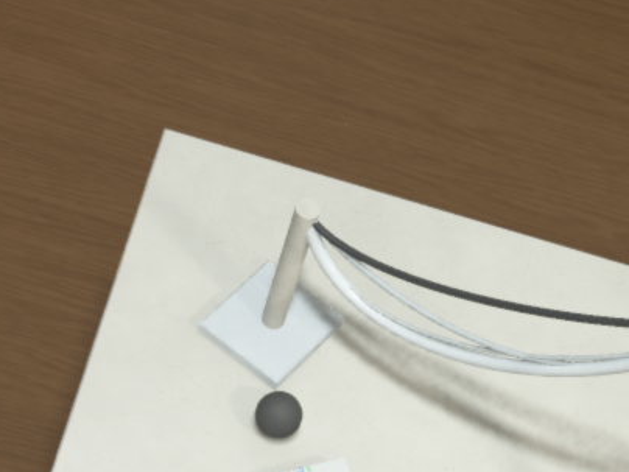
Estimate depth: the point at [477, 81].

I'd estimate 3.57 meters.

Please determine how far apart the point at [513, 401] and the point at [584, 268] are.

That's roughly 0.18 meters.

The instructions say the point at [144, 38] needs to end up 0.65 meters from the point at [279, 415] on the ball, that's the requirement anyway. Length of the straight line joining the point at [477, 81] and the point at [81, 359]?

The distance is about 0.73 meters.

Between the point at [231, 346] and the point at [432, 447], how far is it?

Roughly 0.2 meters.

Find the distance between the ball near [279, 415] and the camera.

Approximately 2.33 meters.

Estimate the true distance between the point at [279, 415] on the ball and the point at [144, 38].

Just about 1.26 meters.

